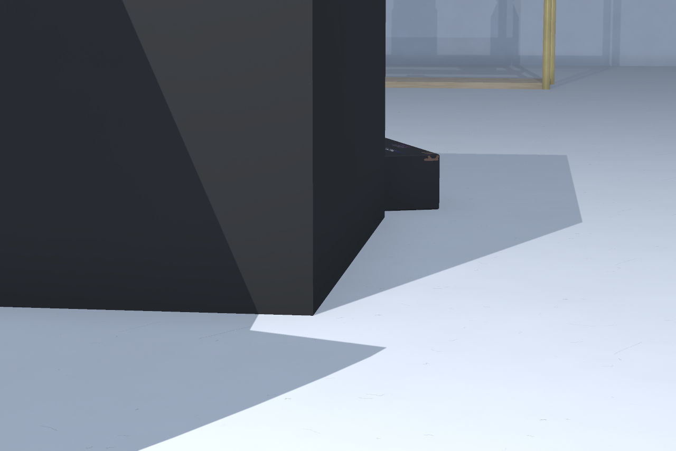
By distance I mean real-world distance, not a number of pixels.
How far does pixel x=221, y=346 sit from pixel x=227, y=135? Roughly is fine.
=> Looks like 10 cm.
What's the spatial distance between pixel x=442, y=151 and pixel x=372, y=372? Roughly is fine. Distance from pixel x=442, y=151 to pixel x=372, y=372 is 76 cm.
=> From what you told me, 76 cm.
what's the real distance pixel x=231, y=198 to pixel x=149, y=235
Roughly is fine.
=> I get 4 cm.
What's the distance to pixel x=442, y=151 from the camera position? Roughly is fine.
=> The depth is 122 cm.
